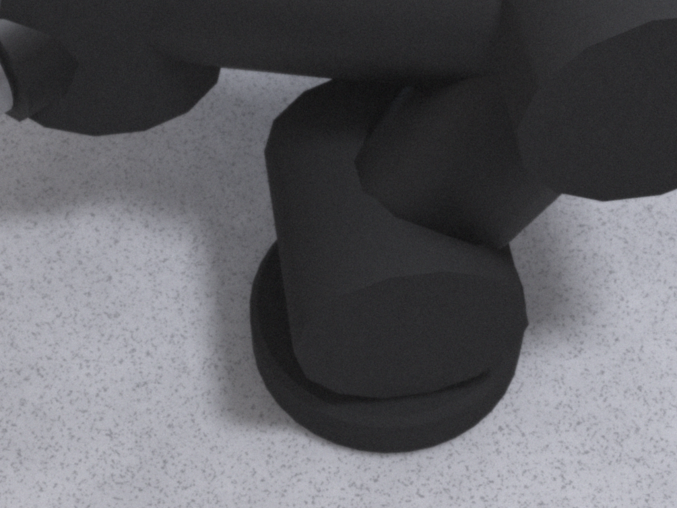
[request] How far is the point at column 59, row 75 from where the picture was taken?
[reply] Around 63 centimetres.
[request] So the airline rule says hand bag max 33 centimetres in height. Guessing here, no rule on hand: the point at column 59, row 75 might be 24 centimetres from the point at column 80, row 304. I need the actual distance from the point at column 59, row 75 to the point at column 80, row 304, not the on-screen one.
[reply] Around 17 centimetres.
